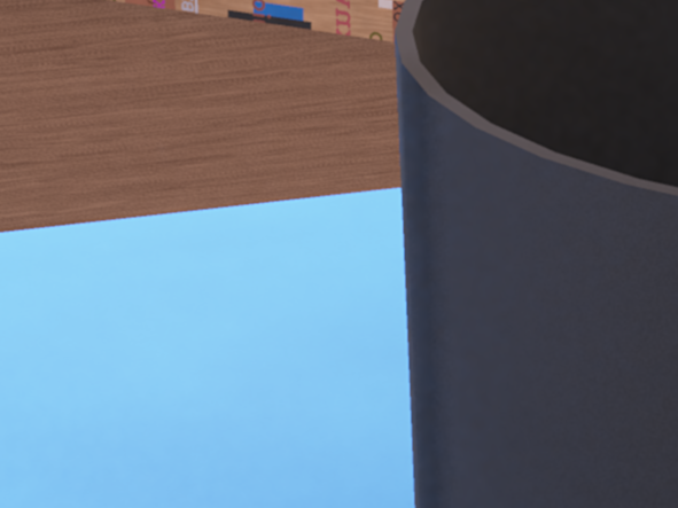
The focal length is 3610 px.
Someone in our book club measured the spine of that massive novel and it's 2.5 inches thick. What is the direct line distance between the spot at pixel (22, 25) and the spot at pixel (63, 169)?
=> About 16.2 inches
